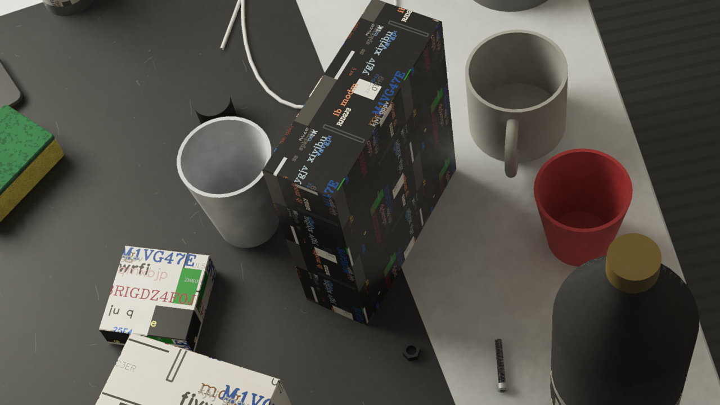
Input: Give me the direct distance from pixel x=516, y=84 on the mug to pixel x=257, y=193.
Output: Roughly 27.6 cm.
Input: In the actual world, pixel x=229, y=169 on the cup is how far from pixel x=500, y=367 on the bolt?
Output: roughly 28.8 cm
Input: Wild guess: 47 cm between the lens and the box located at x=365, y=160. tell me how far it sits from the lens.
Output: It's roughly 89.6 cm from the lens.
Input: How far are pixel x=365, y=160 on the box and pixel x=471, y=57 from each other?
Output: About 22.1 cm.
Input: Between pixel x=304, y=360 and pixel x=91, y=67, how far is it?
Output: Close to 38.4 cm.
